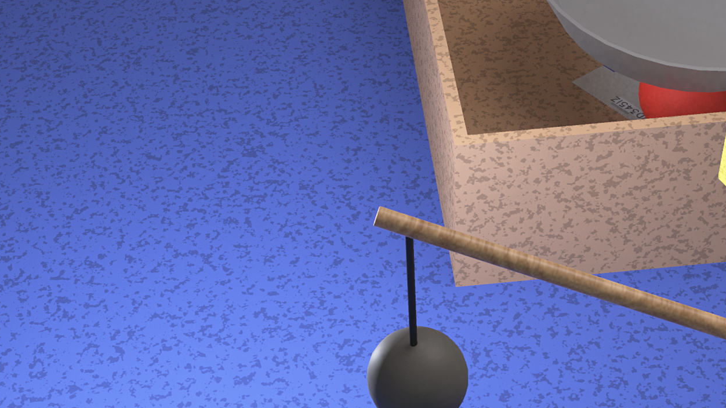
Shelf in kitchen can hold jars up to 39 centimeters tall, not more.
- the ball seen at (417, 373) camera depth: 32 centimeters
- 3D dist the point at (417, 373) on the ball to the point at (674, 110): 57 centimeters
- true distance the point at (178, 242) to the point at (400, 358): 53 centimeters
